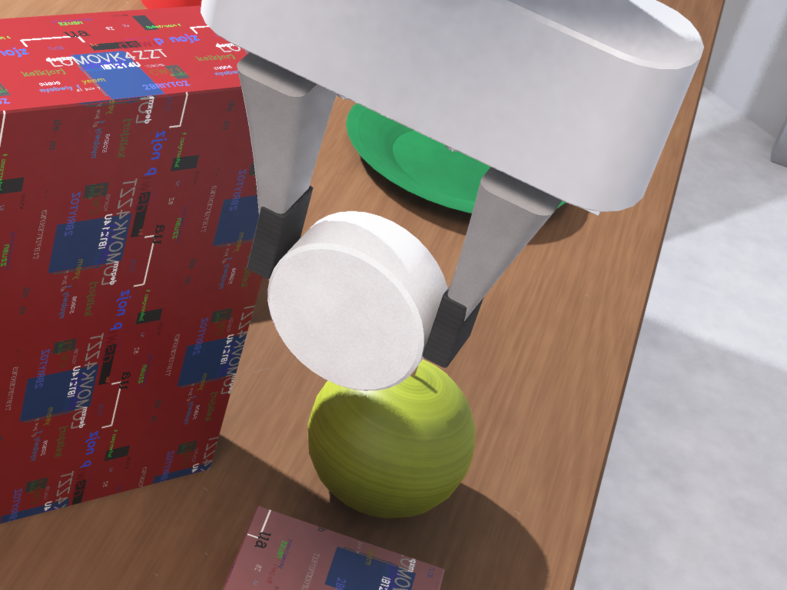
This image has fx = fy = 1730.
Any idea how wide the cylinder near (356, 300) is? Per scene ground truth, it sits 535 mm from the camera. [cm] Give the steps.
Depth ≈ 53.5 cm (from the question)
Endpoints: (292, 247), (423, 351)
Apparent size = √((423 - 292)² + (351 - 247)²) = 167 px
Physical size = depth × apparent size / focal length = 53.5 × 167 / 1730 = 5.2 cm
